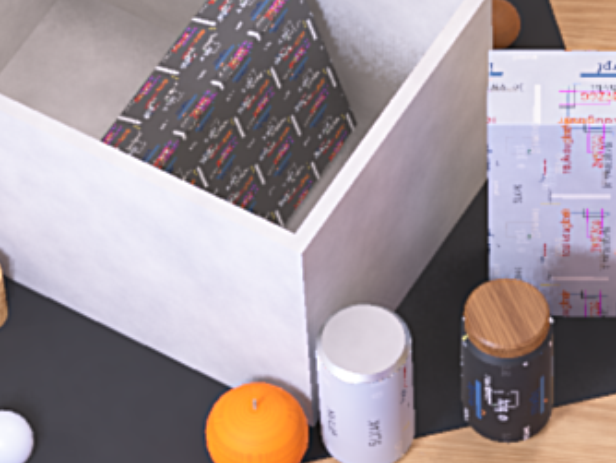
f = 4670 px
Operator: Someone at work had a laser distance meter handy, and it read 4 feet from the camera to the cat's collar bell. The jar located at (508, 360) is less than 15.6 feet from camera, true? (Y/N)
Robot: Y
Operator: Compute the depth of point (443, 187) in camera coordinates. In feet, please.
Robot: 11.1
